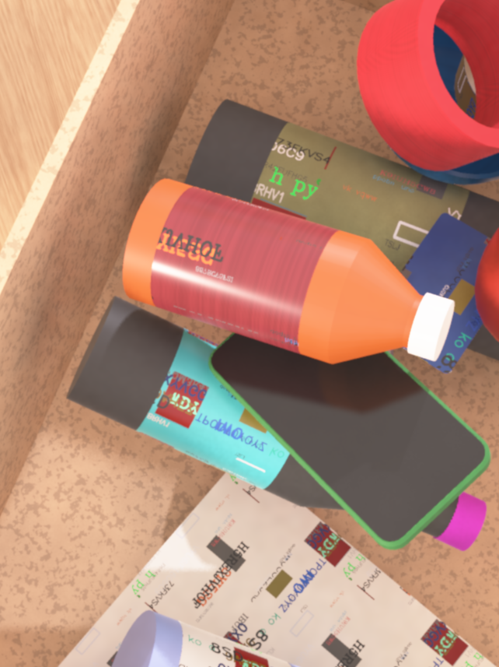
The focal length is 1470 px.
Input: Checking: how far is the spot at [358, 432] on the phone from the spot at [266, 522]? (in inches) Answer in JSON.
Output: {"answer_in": 6.2}
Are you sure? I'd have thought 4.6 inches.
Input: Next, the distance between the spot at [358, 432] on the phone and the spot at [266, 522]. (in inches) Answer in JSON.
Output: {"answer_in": 6.2}
